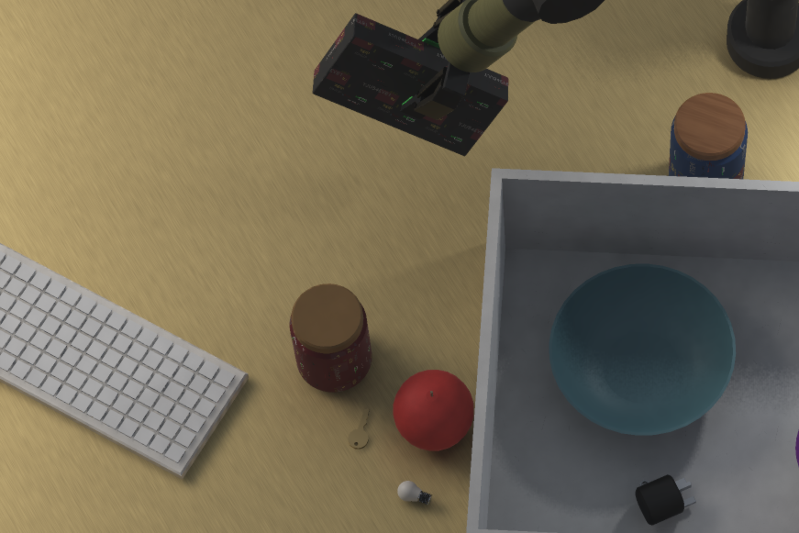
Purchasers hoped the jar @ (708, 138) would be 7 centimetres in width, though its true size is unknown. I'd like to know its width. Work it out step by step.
Depth: about 333.6 cm
Endpoints: (671, 133), (747, 136)
Apparent span = sqrt((747 - 671)^2 + (136 - 133)^2) = 76 px
Focal length: about 3240 px
Actual span = depth * apparent span / focal length = 333.6 * 76 / 3240 = 7.8 cm
